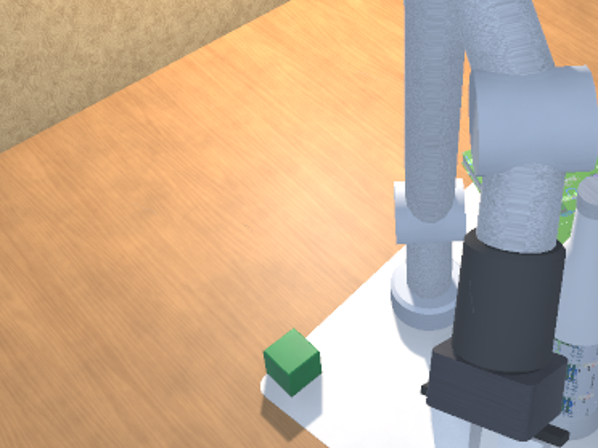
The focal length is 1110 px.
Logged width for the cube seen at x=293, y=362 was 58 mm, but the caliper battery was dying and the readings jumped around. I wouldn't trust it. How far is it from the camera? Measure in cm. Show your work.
Real size ~ 4.8 cm
Opposite edges: (274, 380), (310, 343)
Size in the image = sqrt((310 - 274)**2 + (380 - 343)**2) = 52 px
Depth = focal length * real size / size in the image = 1110 * 4.8 / 52 = 102.5 cm
